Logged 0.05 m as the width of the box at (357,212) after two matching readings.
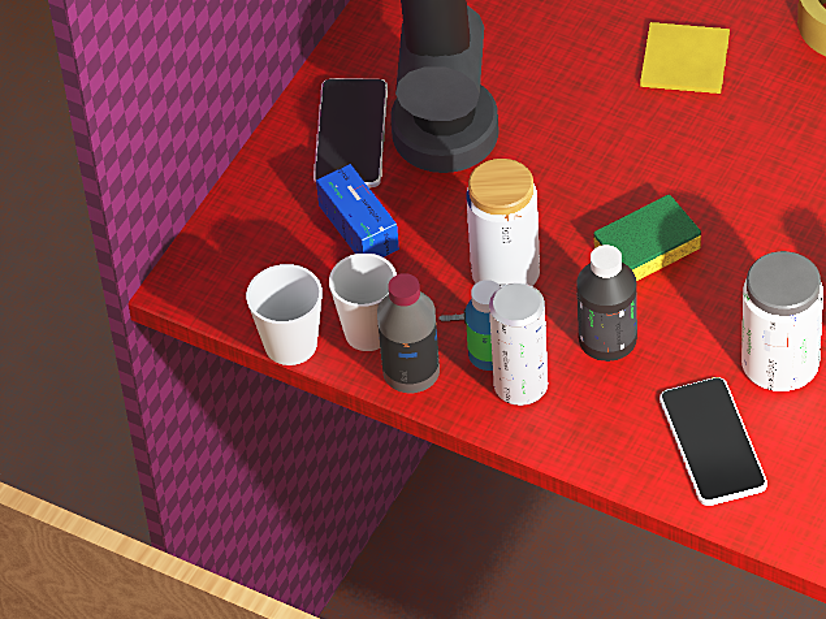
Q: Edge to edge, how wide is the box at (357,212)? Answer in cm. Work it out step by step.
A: Real size ≈ 5.0 cm (your figure)
No estimate is needed, so the answer is 5.0 cm.
